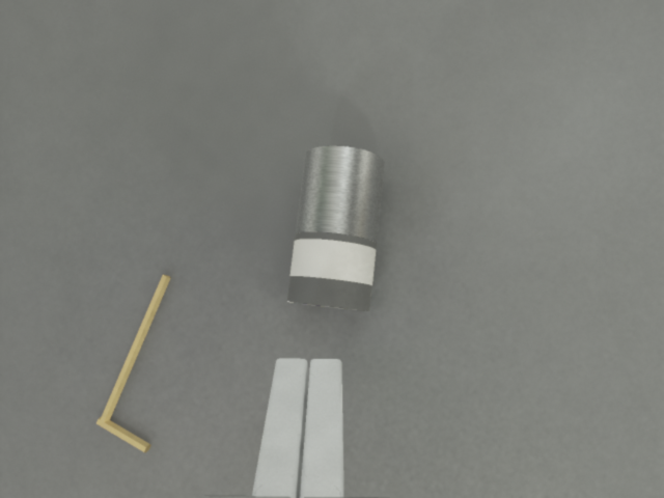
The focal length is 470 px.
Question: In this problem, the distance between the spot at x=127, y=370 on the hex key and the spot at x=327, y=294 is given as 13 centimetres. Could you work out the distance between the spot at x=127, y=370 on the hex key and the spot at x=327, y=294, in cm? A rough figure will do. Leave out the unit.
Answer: 13

